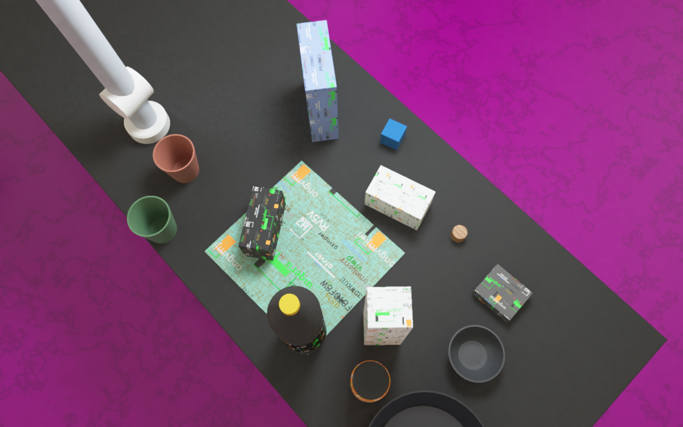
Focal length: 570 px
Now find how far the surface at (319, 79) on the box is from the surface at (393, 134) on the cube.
0.233m
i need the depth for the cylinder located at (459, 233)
1.177m
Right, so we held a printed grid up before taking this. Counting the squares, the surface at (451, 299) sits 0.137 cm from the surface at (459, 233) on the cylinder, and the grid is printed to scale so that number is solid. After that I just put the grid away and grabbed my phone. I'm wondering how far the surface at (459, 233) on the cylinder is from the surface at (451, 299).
It looks closer to 0.137m, so I'd double-check that 0.137 cm.
